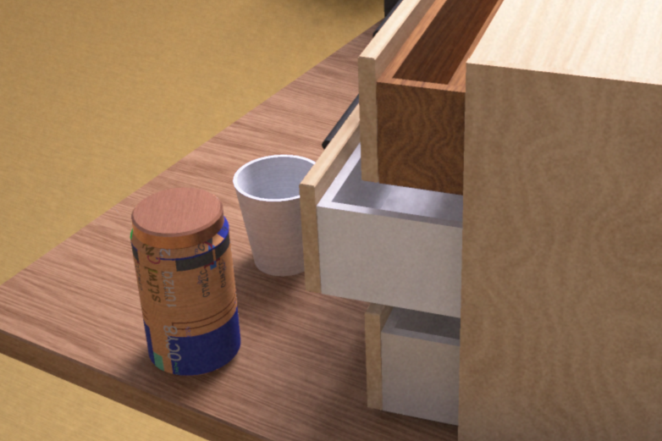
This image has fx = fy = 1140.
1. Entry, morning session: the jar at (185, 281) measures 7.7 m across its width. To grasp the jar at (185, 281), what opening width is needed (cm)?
Roughly 7.7 cm. The 7.7 m figure must have the wrong number or unit.
